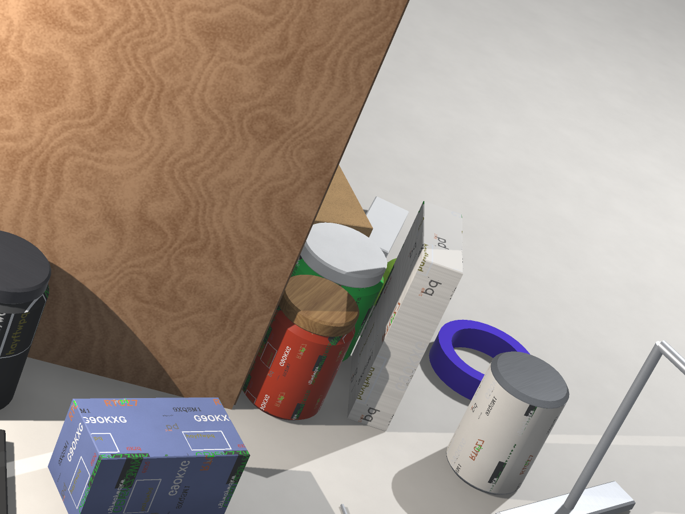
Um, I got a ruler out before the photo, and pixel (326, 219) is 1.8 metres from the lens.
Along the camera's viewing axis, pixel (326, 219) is 1.8 metres out.
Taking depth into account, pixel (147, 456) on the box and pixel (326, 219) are 0.48 metres apart.
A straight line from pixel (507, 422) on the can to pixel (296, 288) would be 0.22 metres long.
